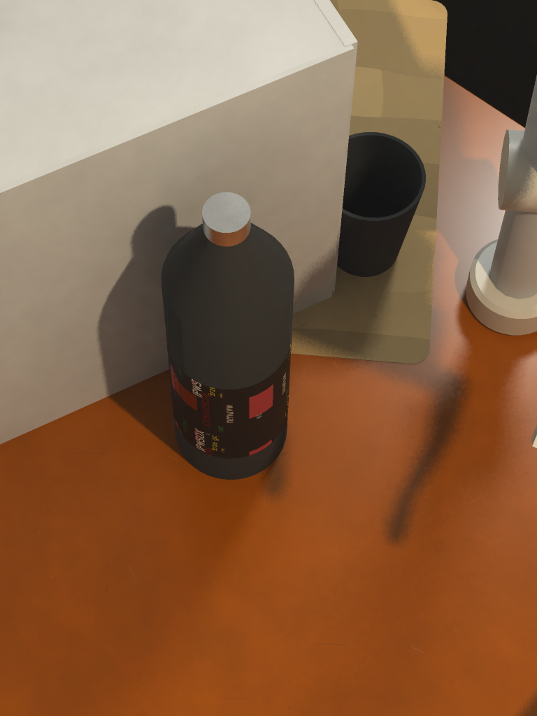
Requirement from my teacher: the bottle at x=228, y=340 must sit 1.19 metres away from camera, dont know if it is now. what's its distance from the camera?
Approximately 1.06 metres.

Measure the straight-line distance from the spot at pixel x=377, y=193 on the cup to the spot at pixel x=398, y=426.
Approximately 0.2 metres.

